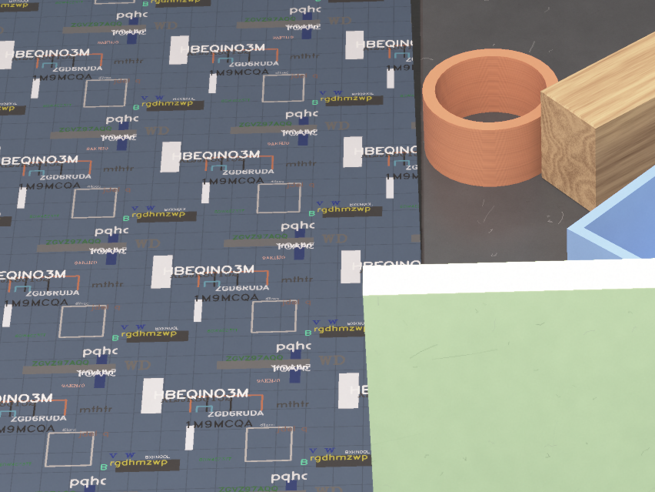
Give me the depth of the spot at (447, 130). Close to 2.63 metres.
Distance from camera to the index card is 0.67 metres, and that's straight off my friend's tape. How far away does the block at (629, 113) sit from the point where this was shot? 2.58 metres from the camera.
